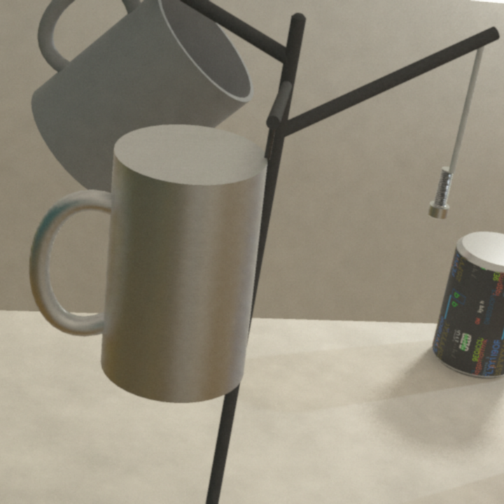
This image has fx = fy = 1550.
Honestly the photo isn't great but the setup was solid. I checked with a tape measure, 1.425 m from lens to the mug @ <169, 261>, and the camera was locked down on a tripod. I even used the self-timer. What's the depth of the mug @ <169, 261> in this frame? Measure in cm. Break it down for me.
Depth ≈ 142.5 cm (as stated)
Answer: 142.5 cm
